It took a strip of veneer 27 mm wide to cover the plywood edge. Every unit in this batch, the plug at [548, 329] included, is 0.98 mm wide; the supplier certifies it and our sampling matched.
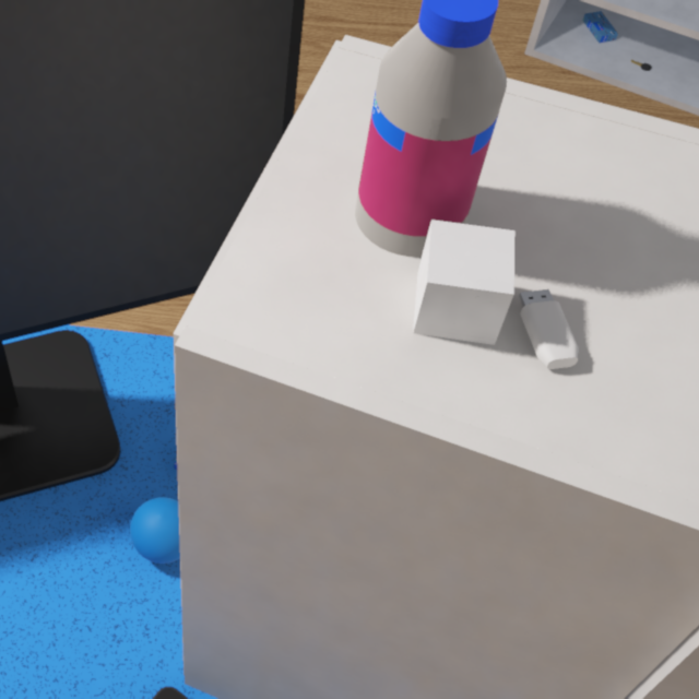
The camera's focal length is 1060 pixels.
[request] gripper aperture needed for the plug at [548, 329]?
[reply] It looks closer to 19 mm, so I'd double-check that 0.98 mm.
